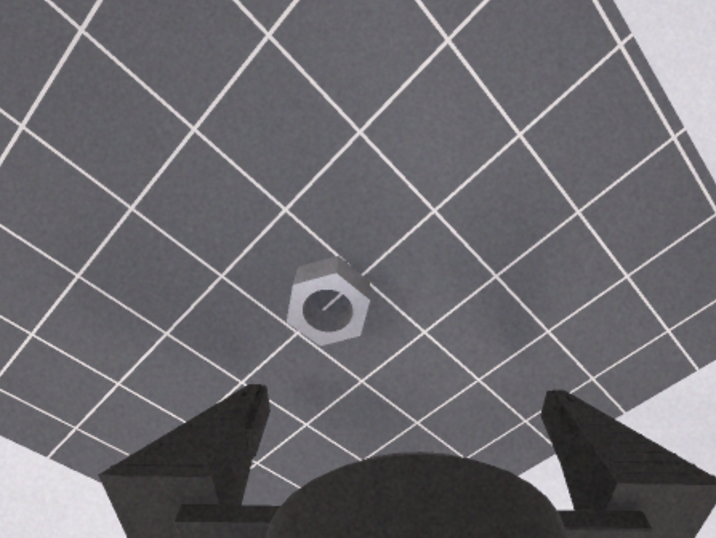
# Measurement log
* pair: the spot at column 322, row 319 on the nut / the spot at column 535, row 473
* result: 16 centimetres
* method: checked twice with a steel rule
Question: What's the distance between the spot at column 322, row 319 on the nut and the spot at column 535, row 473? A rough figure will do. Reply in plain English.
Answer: It's 16 centimetres.

